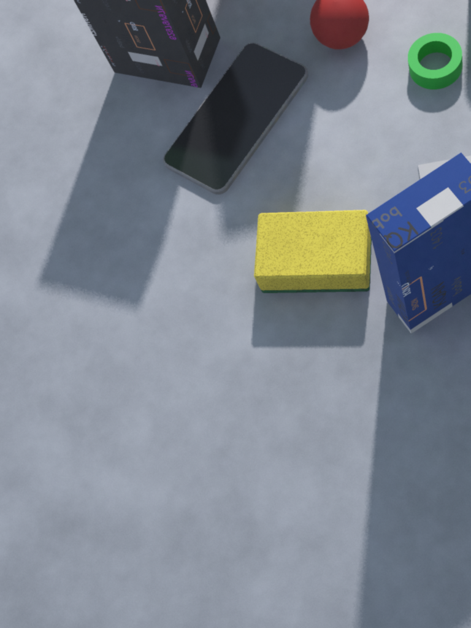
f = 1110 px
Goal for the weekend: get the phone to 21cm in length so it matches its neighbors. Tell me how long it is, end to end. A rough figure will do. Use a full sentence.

The span of the phone along its longest direction is 16cm.

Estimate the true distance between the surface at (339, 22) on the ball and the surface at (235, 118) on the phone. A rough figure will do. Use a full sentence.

The direct distance between the surface at (339, 22) on the ball and the surface at (235, 118) on the phone works out to 13cm.

